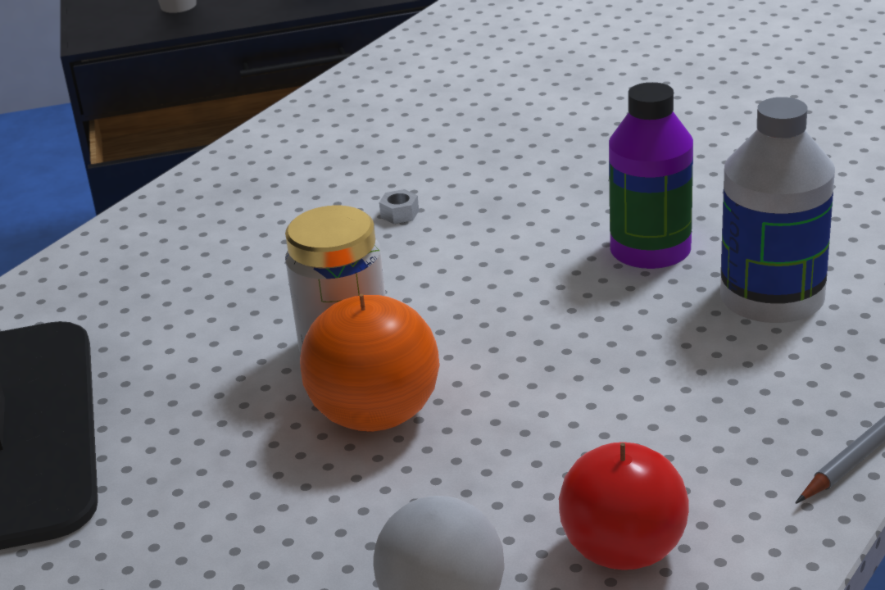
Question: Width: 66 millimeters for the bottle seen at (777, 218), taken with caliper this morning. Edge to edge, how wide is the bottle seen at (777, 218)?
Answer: 66 millimeters.

